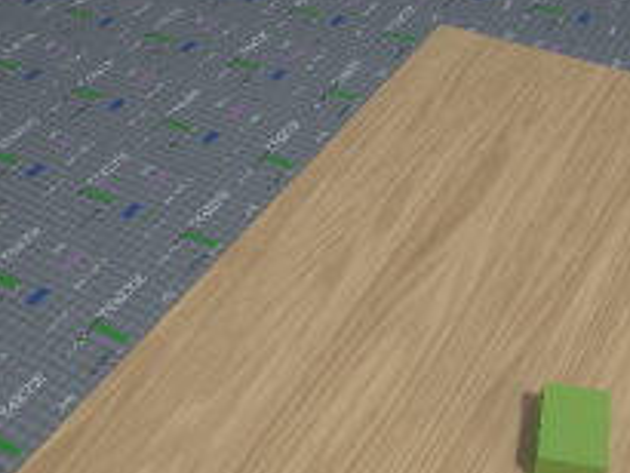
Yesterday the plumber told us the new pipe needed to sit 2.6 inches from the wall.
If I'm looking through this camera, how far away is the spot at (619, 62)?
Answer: about 70.8 inches
